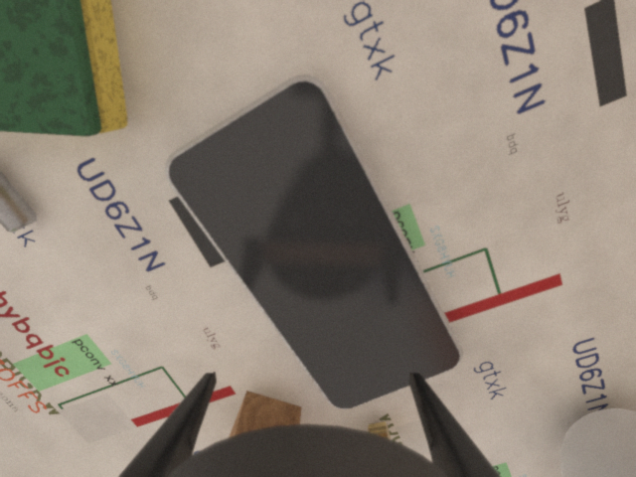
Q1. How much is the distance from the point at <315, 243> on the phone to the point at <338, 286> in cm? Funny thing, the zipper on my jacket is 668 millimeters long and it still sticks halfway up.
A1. 2.1

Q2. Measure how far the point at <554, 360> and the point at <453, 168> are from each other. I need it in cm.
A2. 10.8

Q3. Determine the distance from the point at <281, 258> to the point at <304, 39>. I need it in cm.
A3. 8

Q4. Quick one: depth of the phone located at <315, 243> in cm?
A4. 14.8

